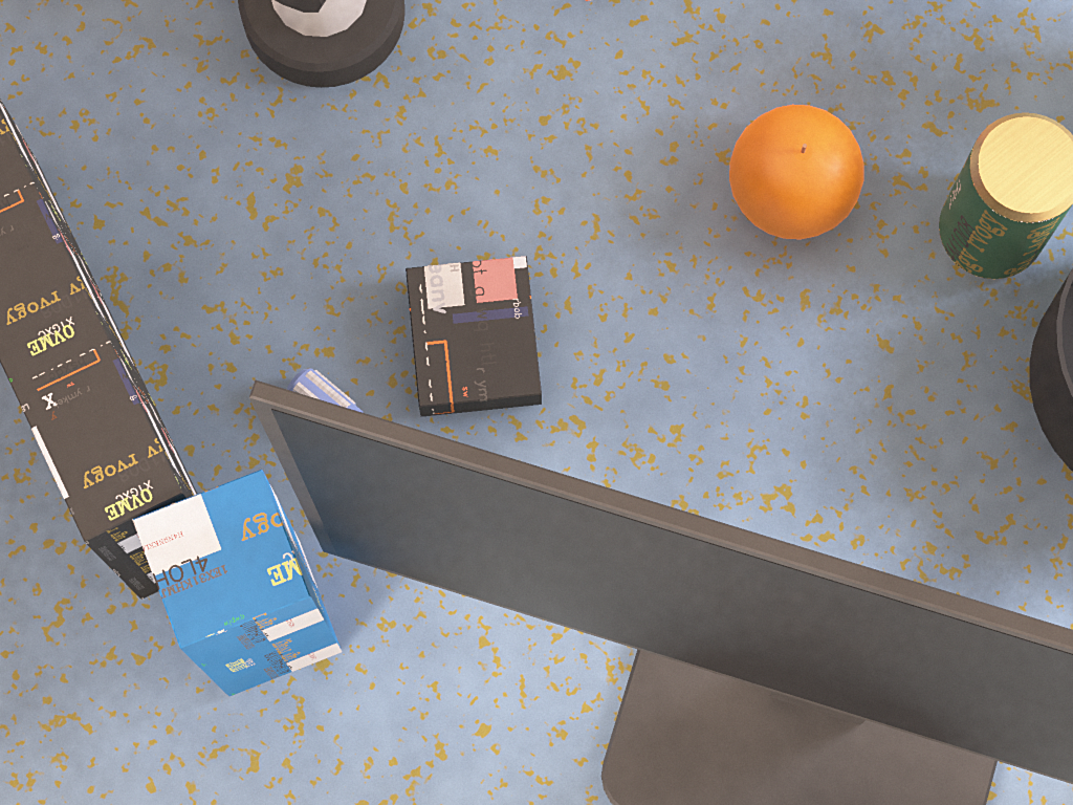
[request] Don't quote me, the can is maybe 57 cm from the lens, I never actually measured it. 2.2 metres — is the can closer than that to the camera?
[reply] Yes.
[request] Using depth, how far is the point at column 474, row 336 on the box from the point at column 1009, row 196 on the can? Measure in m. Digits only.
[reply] 0.33
